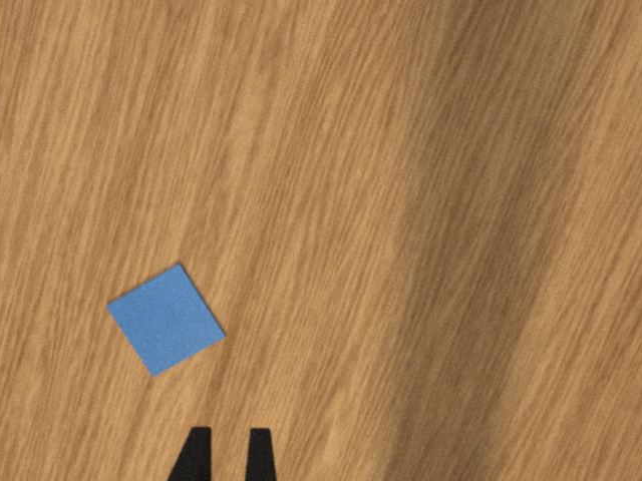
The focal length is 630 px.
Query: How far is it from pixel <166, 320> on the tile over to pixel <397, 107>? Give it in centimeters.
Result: Somewhere around 16.9 centimeters.
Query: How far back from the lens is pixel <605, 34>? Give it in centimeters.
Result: 32.3 centimeters.
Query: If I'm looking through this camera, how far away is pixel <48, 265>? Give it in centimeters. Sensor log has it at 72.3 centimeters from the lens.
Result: 72.3 centimeters, going by the figure you gave.
